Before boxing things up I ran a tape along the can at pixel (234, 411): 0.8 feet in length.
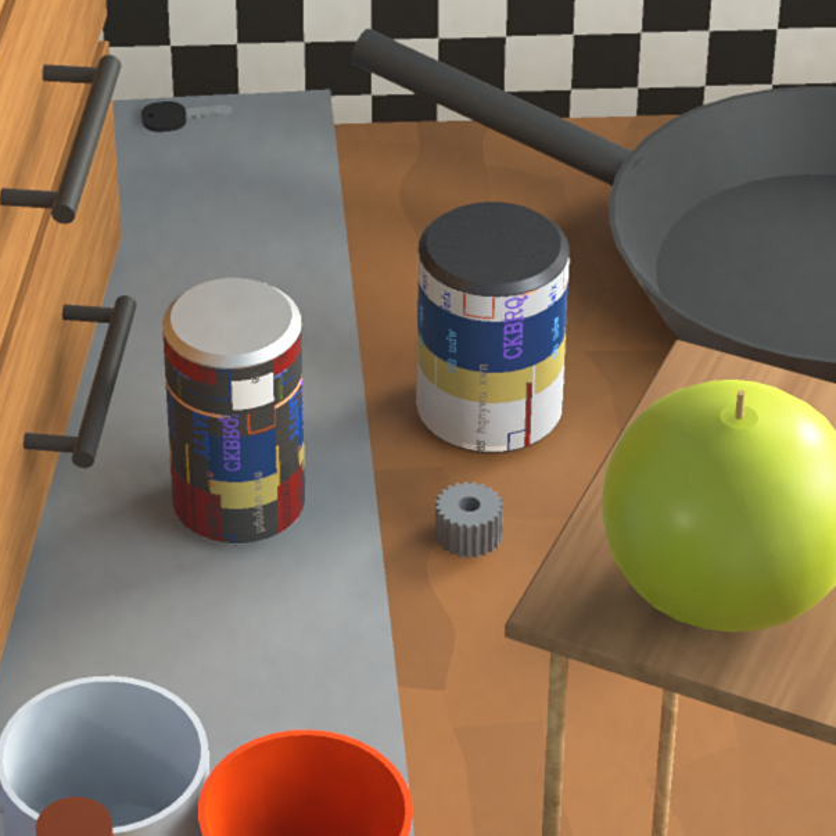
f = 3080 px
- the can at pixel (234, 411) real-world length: 0.8 feet
